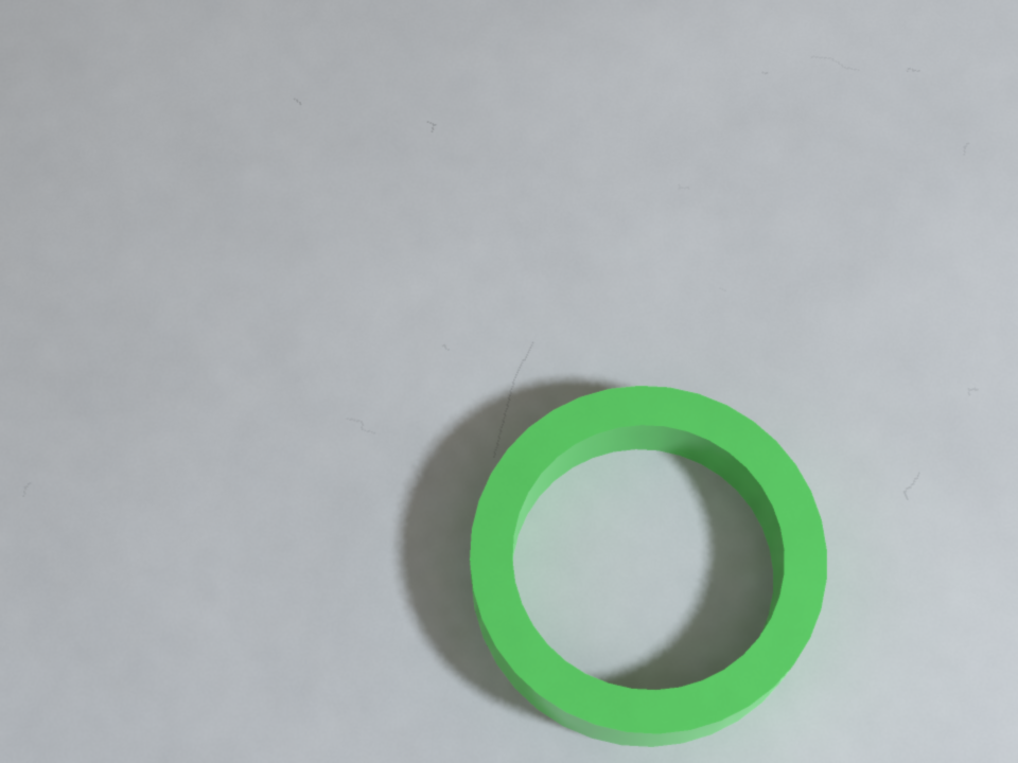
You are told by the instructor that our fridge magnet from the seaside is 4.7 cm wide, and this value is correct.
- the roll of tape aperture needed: 9.9 cm
